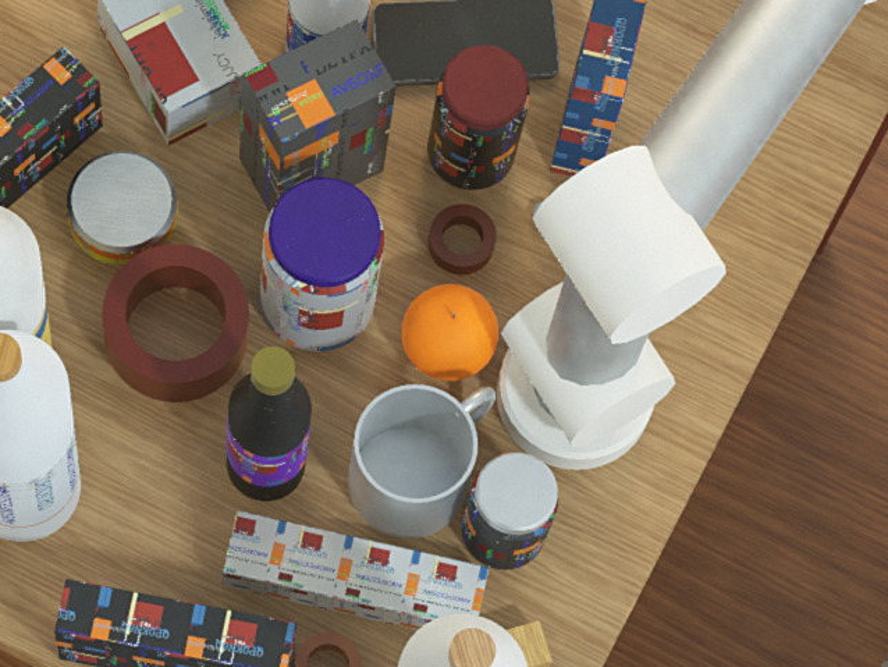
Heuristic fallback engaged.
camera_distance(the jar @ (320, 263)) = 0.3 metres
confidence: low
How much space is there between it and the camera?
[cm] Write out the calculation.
True span ≈ 8.5 cm
Endpoints: (262, 260), (378, 268)
Apparent span = √((378 - 262)² + (268 - 260)²) = 116 px
Focal length ≈ 3160 px
Depth = focal length × true span / apparent span = 3160 × 8.5 / 116 = 231.6 cm
